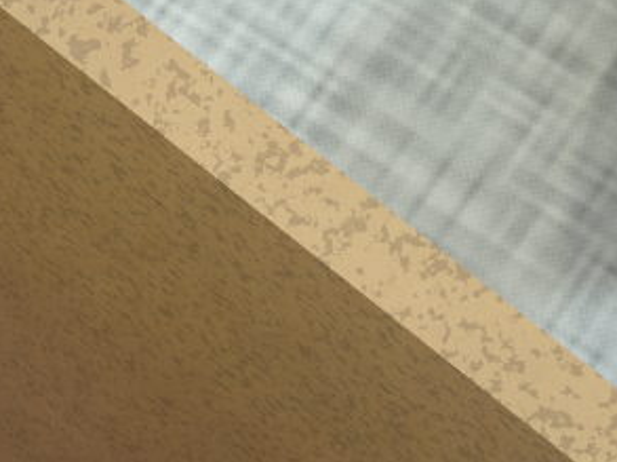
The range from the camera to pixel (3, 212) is 0.432 metres.
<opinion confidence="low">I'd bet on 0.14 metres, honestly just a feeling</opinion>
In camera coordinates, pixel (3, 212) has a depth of 0.432 metres.
